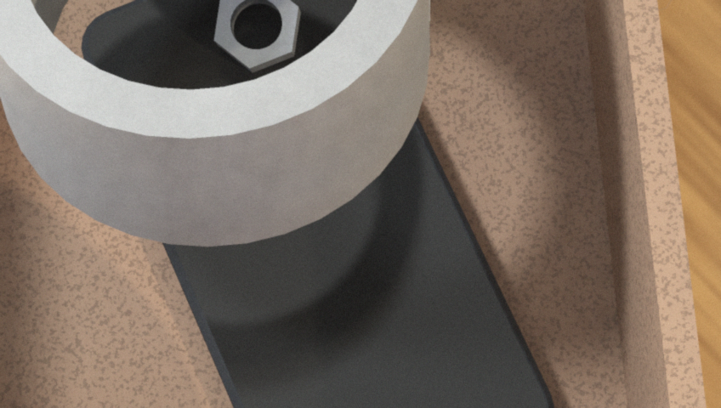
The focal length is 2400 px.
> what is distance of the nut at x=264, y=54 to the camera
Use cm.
58.5
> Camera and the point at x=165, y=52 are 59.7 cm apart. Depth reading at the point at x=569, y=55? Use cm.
60.5
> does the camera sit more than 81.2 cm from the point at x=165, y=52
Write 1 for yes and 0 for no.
0
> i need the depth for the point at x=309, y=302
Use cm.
57.4
